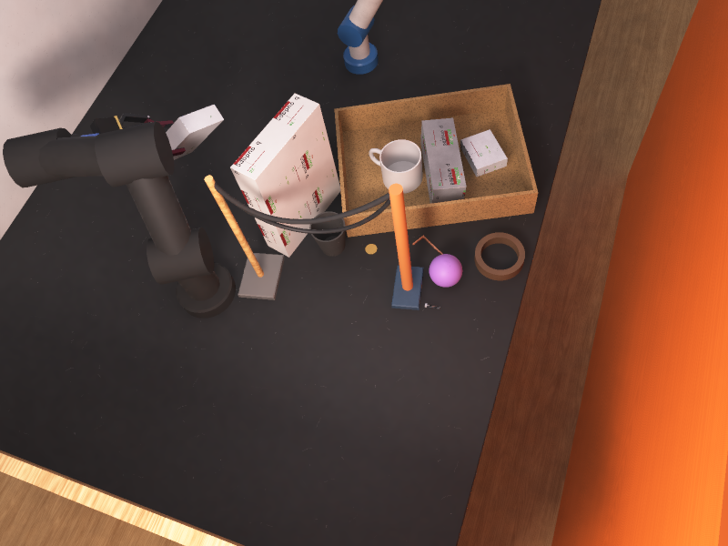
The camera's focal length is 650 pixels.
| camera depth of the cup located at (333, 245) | 1.33 m |
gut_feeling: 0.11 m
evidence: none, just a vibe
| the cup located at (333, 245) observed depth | 1.33 m |
